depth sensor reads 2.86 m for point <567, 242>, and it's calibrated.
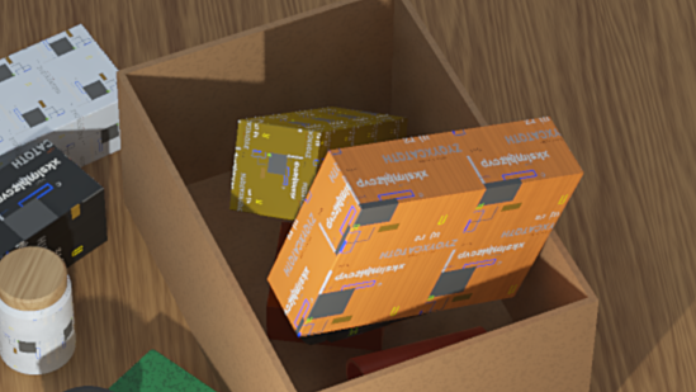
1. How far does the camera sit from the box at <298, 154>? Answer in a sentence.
The box at <298, 154> has a depth from the camera of 2.67 m.
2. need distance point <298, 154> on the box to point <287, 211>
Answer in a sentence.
The direct distance between point <298, 154> on the box and point <287, 211> works out to 0.05 m.
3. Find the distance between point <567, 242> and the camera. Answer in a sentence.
The range from the camera to point <567, 242> is 2.86 m.
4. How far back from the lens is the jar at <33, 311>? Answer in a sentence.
Measured from the camera, the jar at <33, 311> is 2.7 m away.
